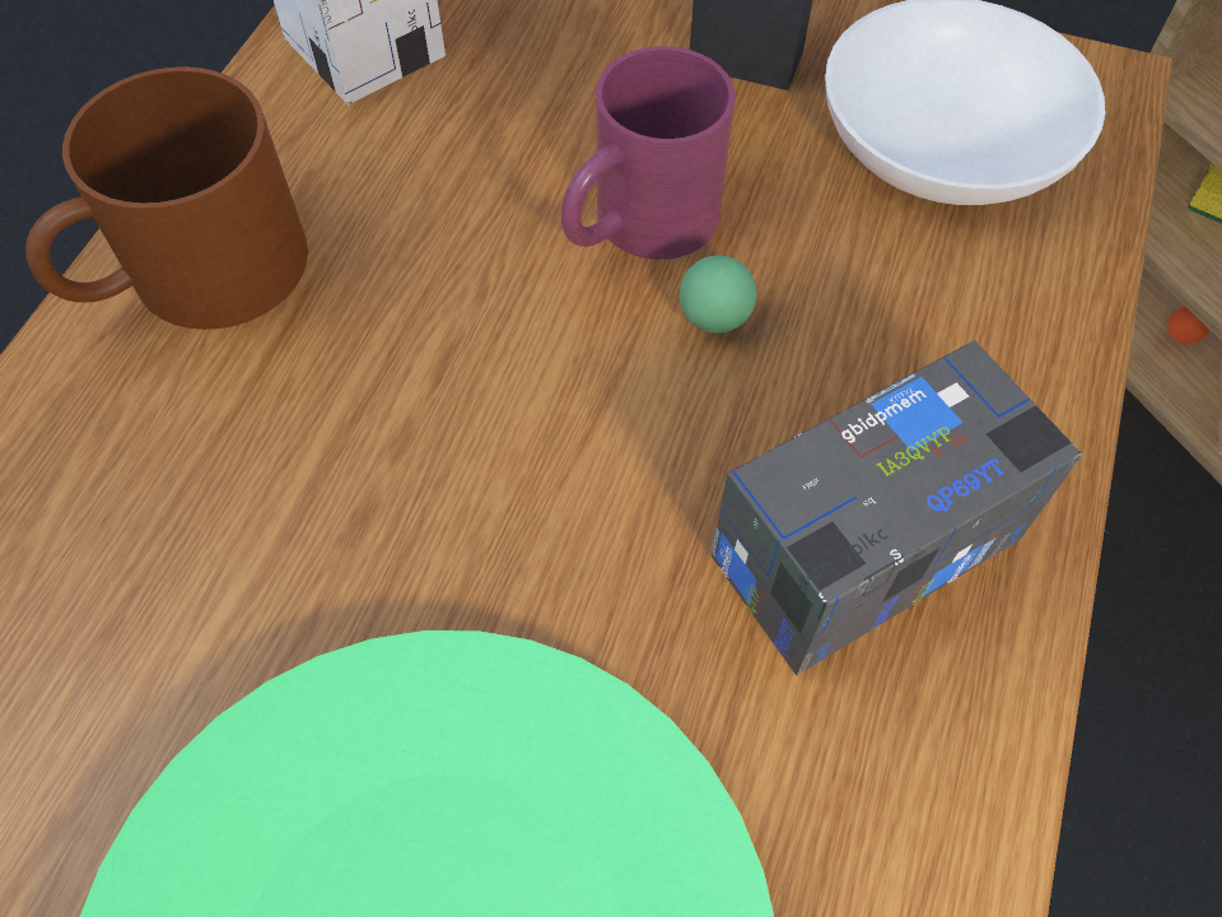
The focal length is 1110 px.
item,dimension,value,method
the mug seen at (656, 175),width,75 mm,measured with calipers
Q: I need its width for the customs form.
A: 75 mm
